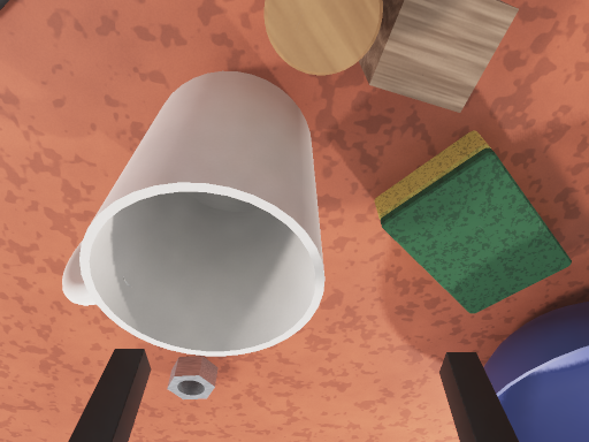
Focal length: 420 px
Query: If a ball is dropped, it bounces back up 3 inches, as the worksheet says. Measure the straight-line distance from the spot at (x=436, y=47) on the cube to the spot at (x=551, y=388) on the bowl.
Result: That's roughly 12.5 inches.
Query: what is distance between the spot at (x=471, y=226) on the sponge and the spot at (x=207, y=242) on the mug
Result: 5.3 inches or so.
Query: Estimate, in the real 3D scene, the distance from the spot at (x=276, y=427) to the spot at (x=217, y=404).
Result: Around 2.6 inches.
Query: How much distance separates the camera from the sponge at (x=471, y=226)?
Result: Roughly 8.6 inches from the viewpoint.
